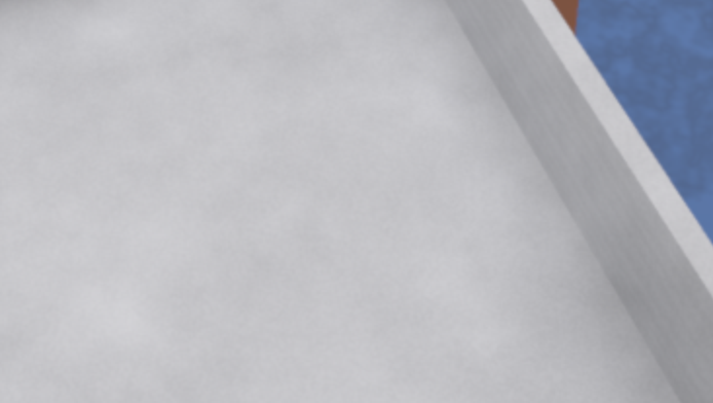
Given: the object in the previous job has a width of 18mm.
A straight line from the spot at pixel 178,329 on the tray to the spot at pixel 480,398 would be 69mm long.
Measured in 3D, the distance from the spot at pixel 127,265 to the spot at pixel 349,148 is 64mm.
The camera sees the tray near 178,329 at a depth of 221mm.
